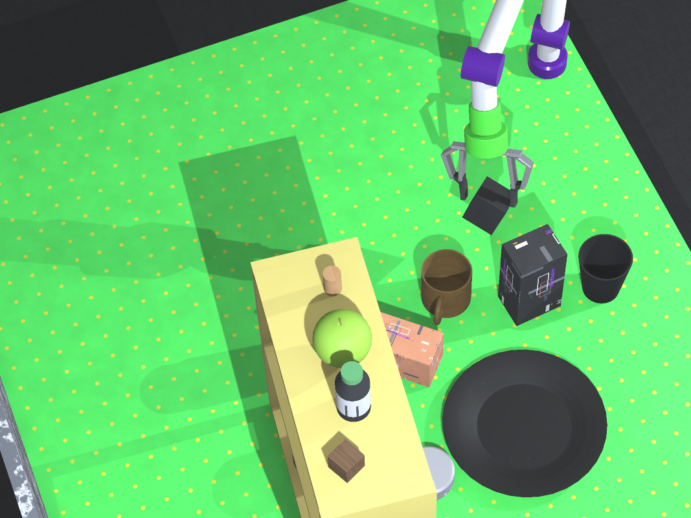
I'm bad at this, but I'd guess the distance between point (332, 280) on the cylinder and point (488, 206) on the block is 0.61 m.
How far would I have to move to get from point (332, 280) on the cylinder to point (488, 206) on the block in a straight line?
0.52 m
